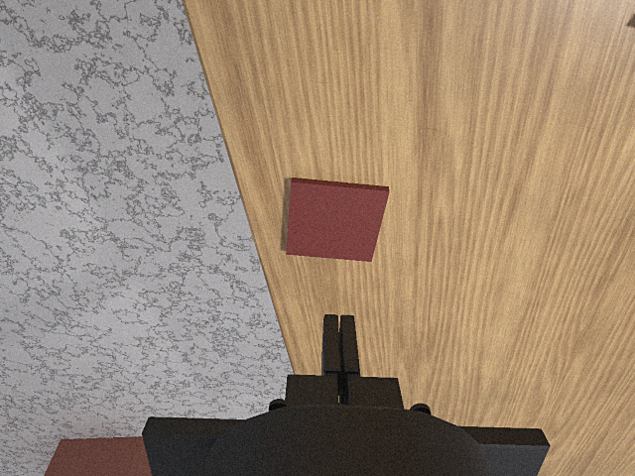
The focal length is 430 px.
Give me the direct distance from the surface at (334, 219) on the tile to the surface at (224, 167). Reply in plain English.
I get 40 inches.
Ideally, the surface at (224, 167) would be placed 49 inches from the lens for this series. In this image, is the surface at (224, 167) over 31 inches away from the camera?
yep
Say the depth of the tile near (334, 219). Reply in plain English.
9 inches or so.
